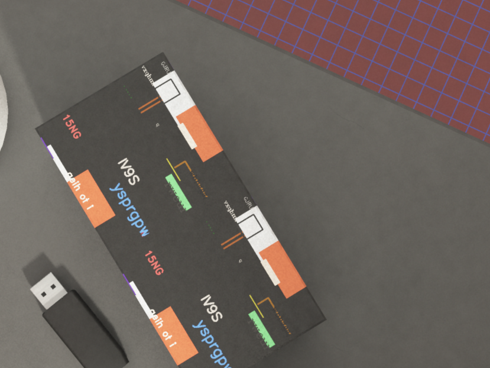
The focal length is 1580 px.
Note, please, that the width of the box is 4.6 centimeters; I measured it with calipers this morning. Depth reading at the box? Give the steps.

Physical size ≈ 4.6 cm (your figure)
Opposite edges: (116, 263), (244, 185)
Size in pixels = √((244 - 116)² + (263 - 185)²) = 150 px
Depth = focal length · physical size / size in pixels = 1580 · 4.6 / 150 = 48.5 cm
